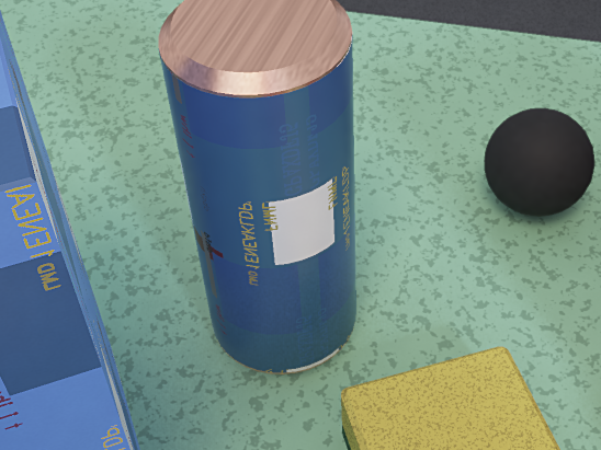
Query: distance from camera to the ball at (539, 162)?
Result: Around 361 mm.
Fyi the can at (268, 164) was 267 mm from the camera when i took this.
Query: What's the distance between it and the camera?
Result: 267 mm.
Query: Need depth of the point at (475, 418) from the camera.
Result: Around 299 mm.
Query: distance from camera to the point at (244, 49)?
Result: Around 255 mm.
